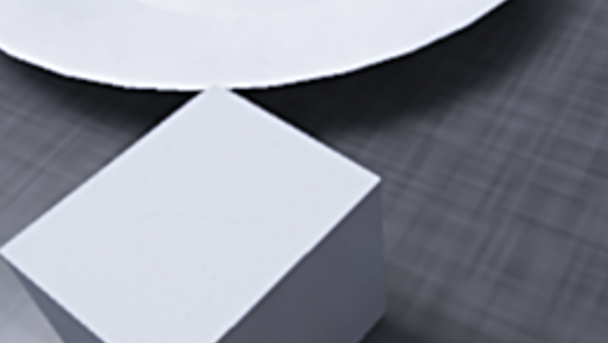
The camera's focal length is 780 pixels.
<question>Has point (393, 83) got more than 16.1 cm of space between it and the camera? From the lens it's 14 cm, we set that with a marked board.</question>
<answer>No.</answer>
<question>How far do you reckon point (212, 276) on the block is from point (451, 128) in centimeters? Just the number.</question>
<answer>6.4</answer>
